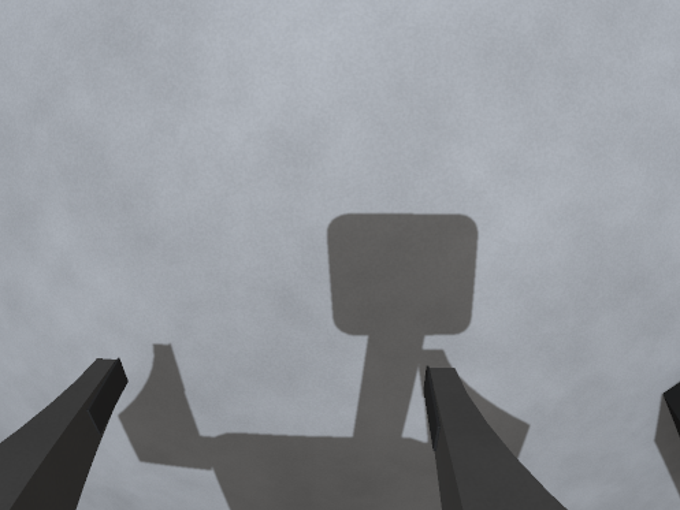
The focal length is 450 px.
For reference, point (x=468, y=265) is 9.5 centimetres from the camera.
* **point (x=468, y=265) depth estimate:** 9.5 centimetres.
